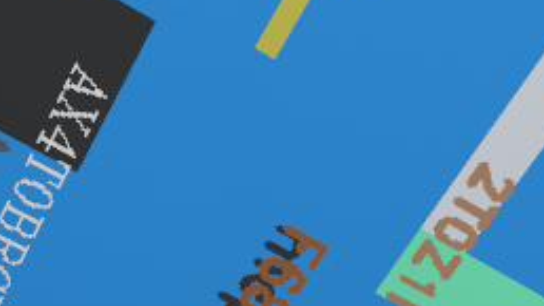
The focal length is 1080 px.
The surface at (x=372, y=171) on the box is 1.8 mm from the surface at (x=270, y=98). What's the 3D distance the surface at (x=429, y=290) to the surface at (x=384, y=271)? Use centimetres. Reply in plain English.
About 0.7 cm.
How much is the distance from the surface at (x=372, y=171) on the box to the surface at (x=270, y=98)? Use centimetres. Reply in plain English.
1.8 mm can't be right. It looks like about 1.8 cm.
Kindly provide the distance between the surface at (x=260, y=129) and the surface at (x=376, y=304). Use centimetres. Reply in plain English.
Straight line: 3.3 cm.
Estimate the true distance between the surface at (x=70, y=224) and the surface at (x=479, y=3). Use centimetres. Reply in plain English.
Around 6.9 cm, point to point.
